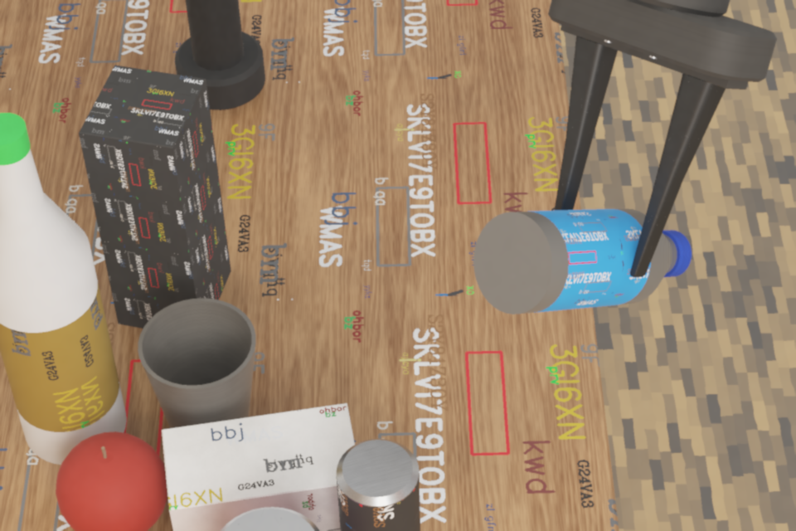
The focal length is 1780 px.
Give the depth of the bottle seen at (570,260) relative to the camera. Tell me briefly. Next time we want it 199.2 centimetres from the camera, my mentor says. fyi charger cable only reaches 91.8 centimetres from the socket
About 101.9 centimetres.
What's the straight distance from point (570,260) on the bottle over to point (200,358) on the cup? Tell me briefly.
I get 40 centimetres.
